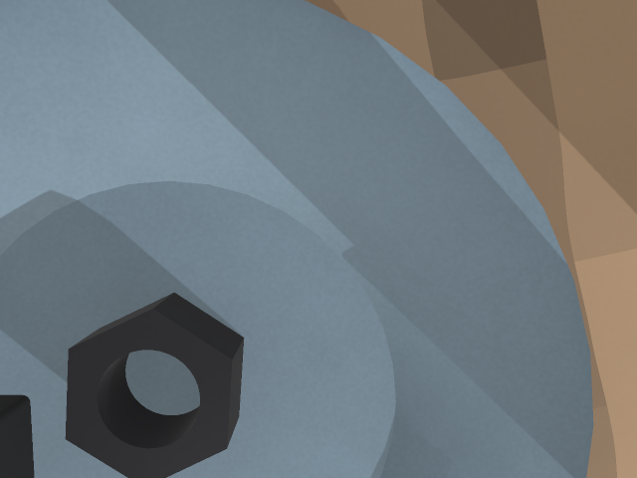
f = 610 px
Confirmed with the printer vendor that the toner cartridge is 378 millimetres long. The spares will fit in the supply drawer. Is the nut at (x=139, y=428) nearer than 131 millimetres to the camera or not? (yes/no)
yes

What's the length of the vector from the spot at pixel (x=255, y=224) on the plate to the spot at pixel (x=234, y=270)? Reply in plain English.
From the spot at pixel (x=255, y=224) on the plate to the spot at pixel (x=234, y=270) it is 9 millimetres.

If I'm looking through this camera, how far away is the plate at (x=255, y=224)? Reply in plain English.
Measured from the camera, the plate at (x=255, y=224) is 110 millimetres away.

